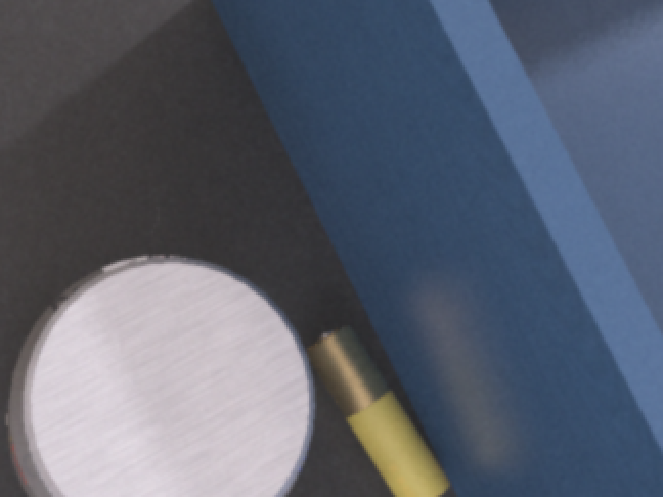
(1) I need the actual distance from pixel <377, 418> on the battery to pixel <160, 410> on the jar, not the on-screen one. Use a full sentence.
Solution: The distance from pixel <377, 418> on the battery to pixel <160, 410> on the jar is 11.3 cm.
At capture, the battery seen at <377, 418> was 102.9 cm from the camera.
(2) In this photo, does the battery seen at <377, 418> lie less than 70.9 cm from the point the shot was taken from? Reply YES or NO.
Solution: NO
